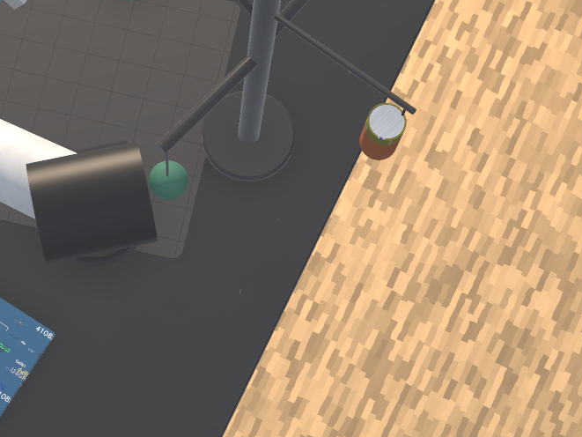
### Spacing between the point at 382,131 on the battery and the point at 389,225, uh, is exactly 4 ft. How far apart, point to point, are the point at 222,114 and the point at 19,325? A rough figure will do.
1 ft.

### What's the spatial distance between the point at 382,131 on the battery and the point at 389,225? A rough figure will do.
4 ft.

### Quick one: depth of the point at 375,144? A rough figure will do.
4 ft.

